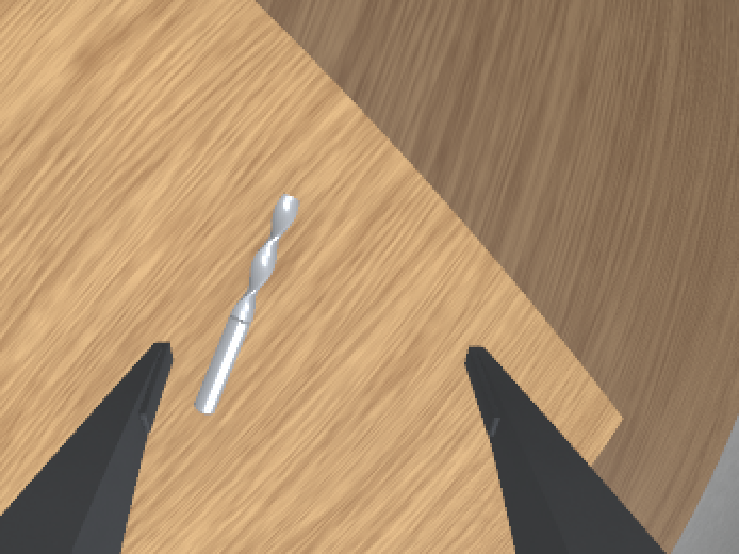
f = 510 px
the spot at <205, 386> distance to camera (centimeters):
17.2
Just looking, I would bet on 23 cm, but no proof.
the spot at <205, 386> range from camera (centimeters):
17.2
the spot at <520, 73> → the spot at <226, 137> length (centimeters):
13.5
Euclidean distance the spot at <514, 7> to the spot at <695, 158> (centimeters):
17.8
